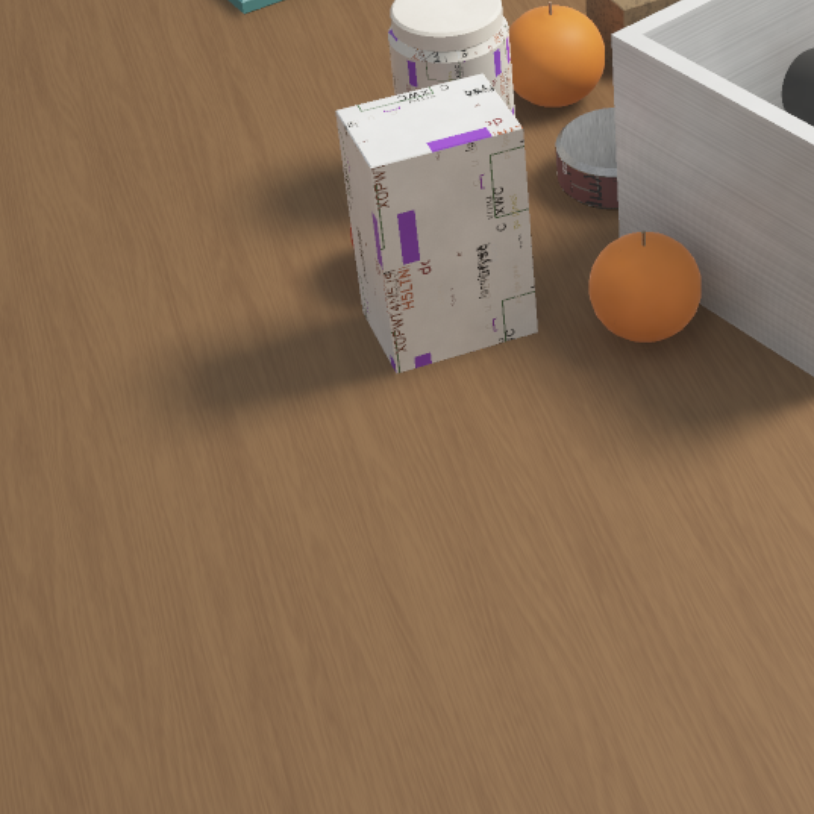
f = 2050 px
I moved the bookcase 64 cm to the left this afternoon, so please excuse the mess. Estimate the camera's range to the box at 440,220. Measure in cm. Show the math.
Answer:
True size ≈ 17.1 cm
Opposite edges: (424, 88), (461, 354)
Size in the image = √((461 − 424)² + (354 − 88)²) = 269 px
Distance = focal length × true size / size in the image = 2050 × 17.1 / 269 = 130.3 cm
